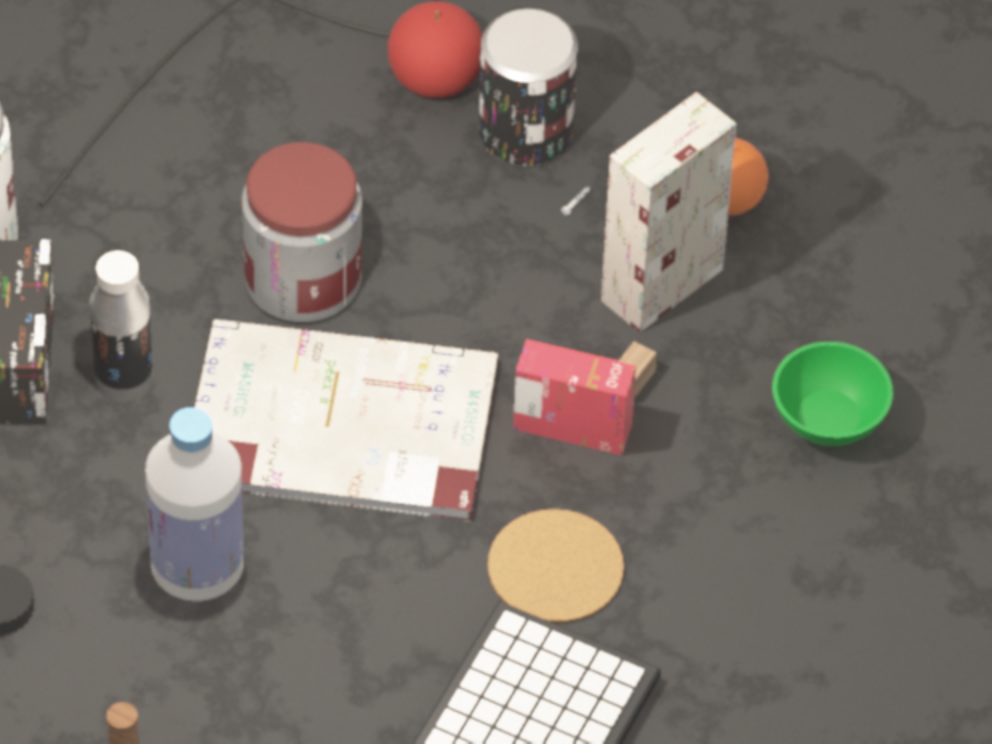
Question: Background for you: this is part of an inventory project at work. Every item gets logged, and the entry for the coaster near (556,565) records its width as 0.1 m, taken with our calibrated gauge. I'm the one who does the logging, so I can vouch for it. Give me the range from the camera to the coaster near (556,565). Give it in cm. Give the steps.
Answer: Real span ~ 10.0 cm (as stated)
Edges: (496, 539), (616, 589)
Apparent span = sqrt((616 - 496)**2 + (589 - 539)**2) = 130 px
Focal length ~ 4890 px
Depth = focal length * real span / apparent span = 4890 * 10.0 / 130 = 376.2 cm
